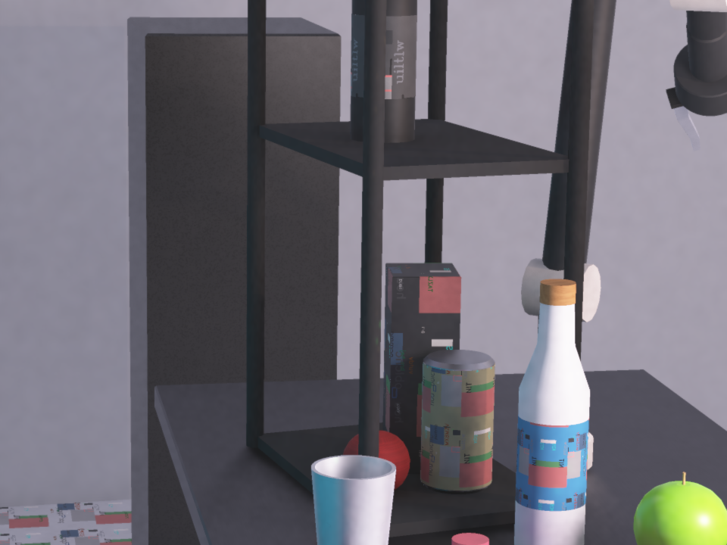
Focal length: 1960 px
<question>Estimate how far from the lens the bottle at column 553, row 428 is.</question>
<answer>approx. 1.64 m</answer>
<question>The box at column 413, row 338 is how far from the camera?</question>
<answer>approx. 1.82 m</answer>
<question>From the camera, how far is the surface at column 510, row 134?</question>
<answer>approx. 4.24 m</answer>
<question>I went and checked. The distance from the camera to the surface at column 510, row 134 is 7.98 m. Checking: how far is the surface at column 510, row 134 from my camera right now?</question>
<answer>7.98 m</answer>
